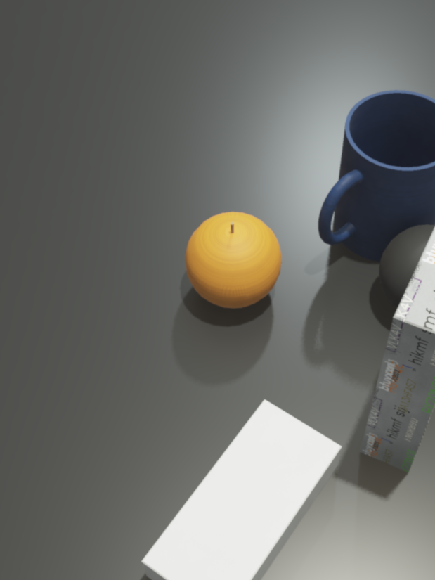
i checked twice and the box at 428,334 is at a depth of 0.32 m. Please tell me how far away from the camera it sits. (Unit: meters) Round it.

0.32

